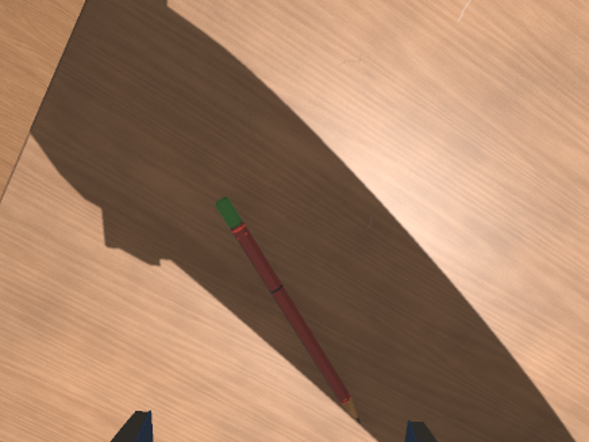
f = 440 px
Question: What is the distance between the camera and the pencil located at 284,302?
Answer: Around 8.6 inches.

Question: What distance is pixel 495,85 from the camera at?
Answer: Around 7.9 inches.

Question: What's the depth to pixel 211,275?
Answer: Around 8.7 inches.

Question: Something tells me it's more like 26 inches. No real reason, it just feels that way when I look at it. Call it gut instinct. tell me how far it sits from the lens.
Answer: Around 8.7 inches.

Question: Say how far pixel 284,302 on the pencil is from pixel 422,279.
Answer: Around 2.8 inches.

